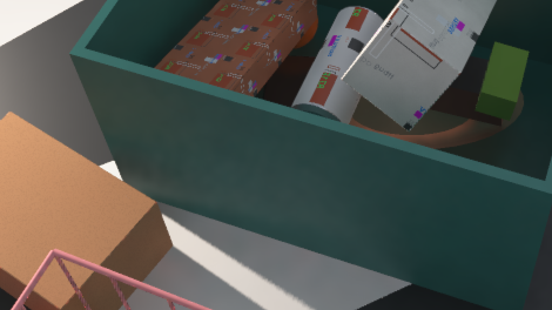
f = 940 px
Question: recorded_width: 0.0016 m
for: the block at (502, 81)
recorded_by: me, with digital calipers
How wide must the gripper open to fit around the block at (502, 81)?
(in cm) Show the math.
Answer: 0.0016 m can't be right, so I'll go by the picture.
Depth ≈ 81.3 cm
Endpoints: (484, 76), (519, 85)
Span in pixels = √((519 − 484)² + (85 − 76)²) = 36 px
Actual span = depth × span in pixels ÷ focal length = 81.3 × 36 ÷ 940 = 3.1 cm
